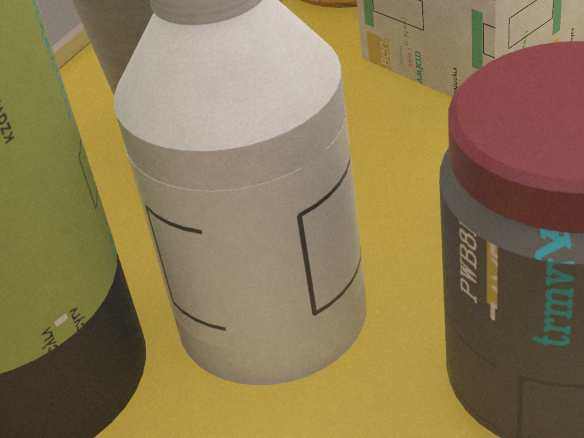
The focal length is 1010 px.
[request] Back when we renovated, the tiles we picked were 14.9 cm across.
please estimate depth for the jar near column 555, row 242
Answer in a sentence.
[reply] The camera is 22.4 cm from the jar near column 555, row 242.
